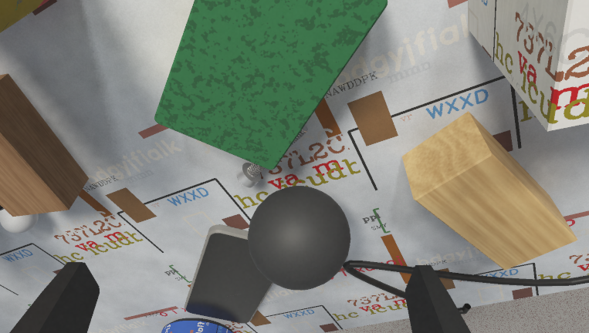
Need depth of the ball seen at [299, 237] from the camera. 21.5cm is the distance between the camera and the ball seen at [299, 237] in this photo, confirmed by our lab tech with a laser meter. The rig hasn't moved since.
21.5cm.

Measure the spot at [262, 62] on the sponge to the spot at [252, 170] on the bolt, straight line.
9.2cm.

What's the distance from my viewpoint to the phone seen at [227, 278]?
33.1cm.

